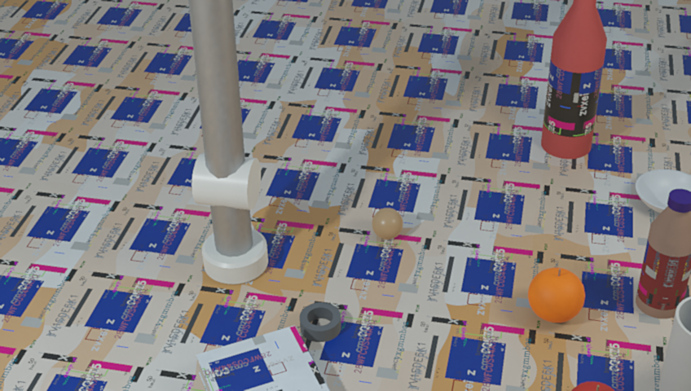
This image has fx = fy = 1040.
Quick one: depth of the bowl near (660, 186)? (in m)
1.5 m
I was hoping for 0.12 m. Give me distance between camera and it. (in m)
1.5 m
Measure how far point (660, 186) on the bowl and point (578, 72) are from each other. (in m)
0.2 m
